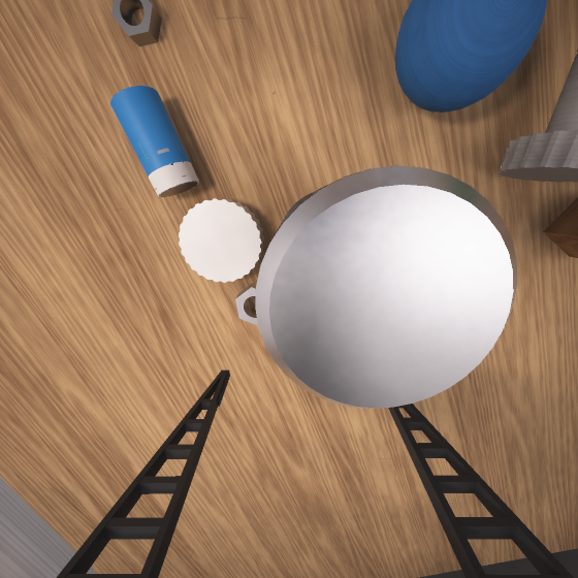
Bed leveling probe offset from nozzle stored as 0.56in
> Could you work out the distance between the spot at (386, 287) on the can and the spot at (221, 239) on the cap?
5in
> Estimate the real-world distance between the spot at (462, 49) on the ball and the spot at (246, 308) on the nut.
7in
